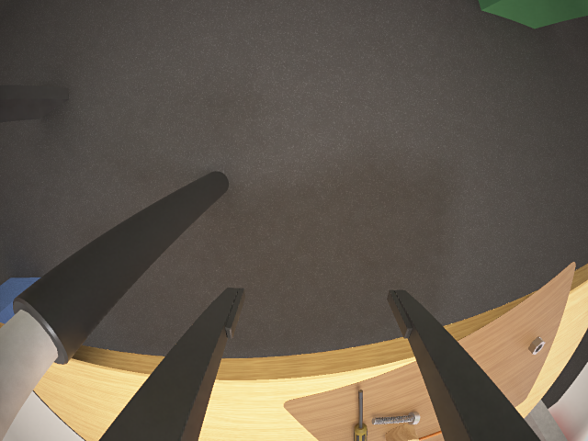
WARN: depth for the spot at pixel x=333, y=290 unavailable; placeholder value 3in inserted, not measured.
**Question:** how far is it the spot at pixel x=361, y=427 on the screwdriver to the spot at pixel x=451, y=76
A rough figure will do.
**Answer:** around 42in

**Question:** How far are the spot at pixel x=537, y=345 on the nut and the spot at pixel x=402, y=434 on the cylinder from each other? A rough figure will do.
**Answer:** around 7in

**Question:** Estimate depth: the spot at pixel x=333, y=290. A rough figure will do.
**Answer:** around 40in

